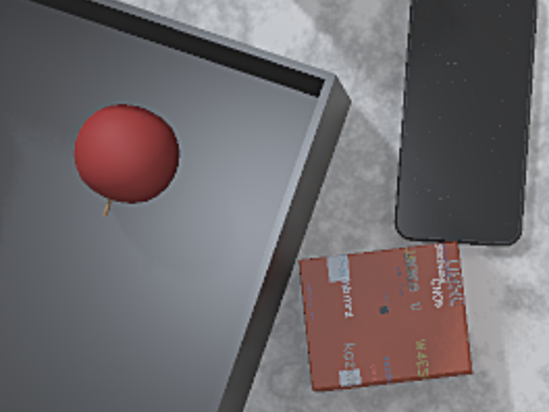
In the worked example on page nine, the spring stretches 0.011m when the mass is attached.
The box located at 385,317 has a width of 0.1m.
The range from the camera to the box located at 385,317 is 2.3m.
